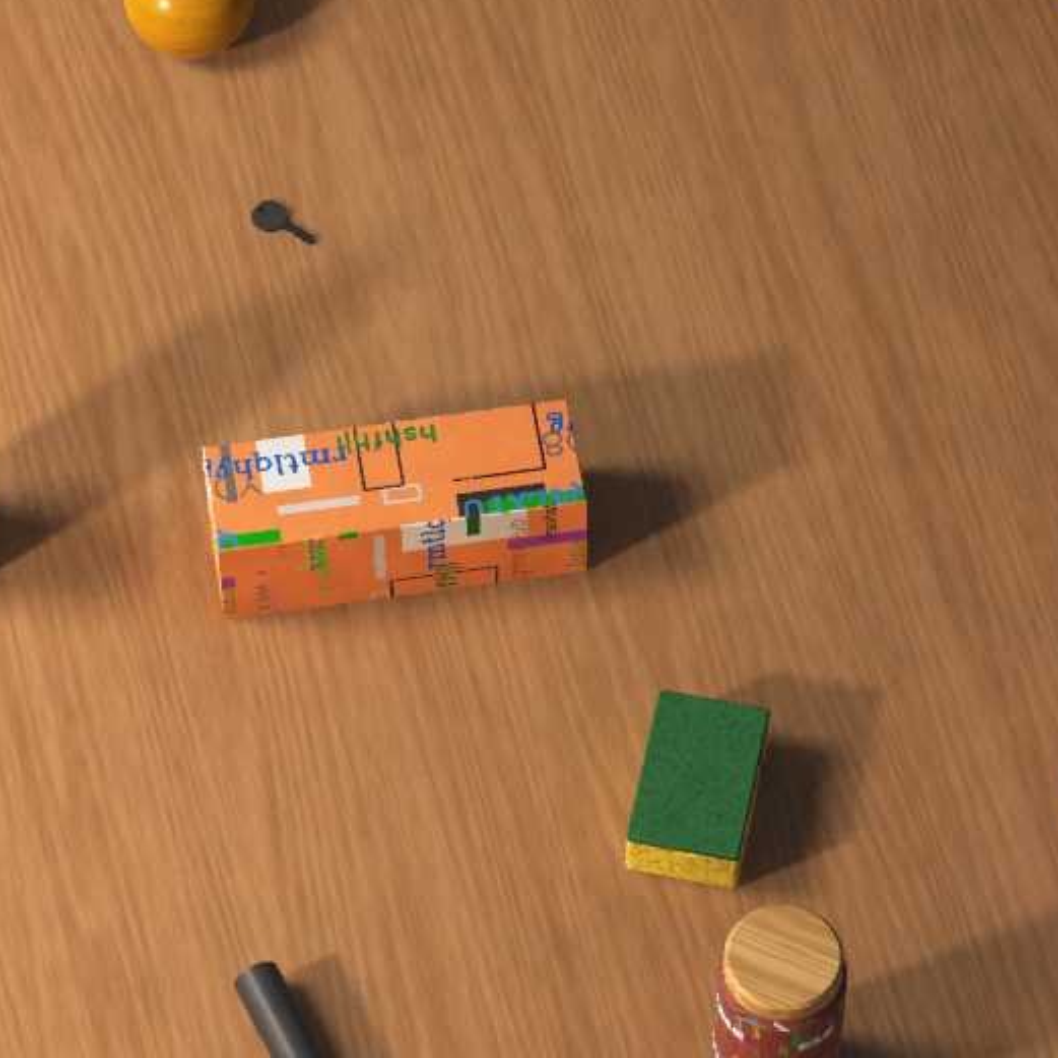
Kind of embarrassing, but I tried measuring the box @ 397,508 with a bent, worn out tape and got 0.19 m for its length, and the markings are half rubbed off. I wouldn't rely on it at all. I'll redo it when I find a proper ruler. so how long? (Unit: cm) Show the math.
Distance from the camera ≈ 291.6 cm
Opposite edges: (211, 533), (581, 483)
Size in pixels = sqrt((581 - 211)^2 + (533 - 483)^2) = 373 px
Focal length ≈ 5410 px
True size = distance from the camera * size in pixels / focal length = 291.6 * 373 / 5410 = 20.1 cm
